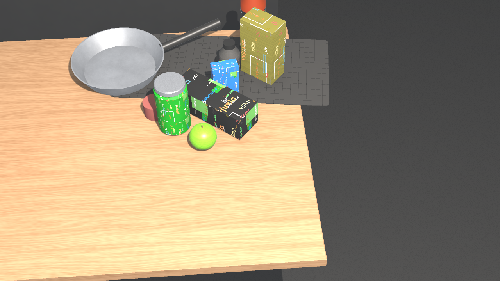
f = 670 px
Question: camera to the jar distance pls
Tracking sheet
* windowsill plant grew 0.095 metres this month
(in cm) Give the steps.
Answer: Actual size ≈ 7.5 cm
Endpoints: (156, 106), (188, 101)
Size in pixels = sqrt((188 - 156)^2 + (106 - 101)^2) = 32 px
Distance from the camera = focal length * actual size / size in pixels = 670 * 7.5 / 32 = 157.0 cm
